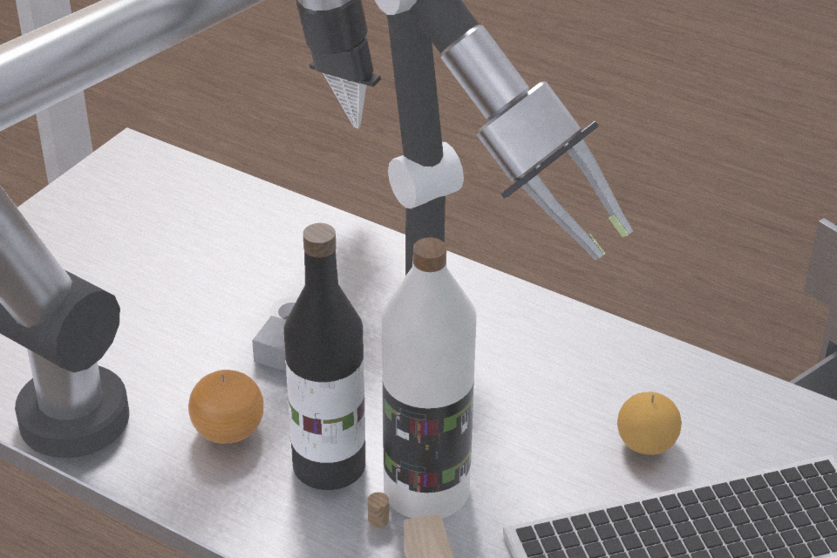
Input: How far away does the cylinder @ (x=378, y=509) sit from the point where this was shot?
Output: Approximately 1.53 metres.
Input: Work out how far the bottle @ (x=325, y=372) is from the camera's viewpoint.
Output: Approximately 1.48 metres.
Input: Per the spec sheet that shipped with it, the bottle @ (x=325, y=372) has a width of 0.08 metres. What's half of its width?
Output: 0.04 metres.
